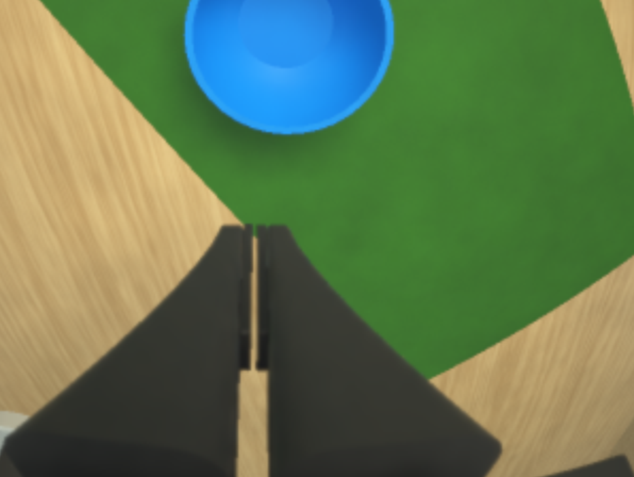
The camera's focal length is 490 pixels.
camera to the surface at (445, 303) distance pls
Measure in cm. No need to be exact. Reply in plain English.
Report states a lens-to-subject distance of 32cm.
The camera depth at the surface at (445, 303) is 32cm.

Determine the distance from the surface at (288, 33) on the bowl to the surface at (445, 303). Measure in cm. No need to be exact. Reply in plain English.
Measured in 3D, the distance from the surface at (288, 33) on the bowl to the surface at (445, 303) is 20cm.

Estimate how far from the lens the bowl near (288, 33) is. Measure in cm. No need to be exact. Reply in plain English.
Seen from the camera, the bowl near (288, 33) lies at a depth of 20cm.

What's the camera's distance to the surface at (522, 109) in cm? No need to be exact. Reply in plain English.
The distance between the lens and the surface at (522, 109) is 24cm.

